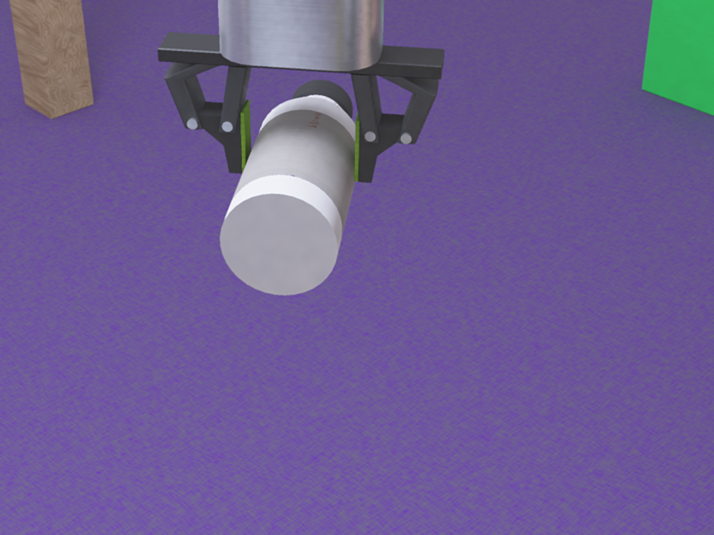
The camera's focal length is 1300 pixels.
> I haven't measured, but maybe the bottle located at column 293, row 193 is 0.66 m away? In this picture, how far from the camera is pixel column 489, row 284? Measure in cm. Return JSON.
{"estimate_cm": 237.9}
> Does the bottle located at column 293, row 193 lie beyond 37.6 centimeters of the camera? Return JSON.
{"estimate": true}
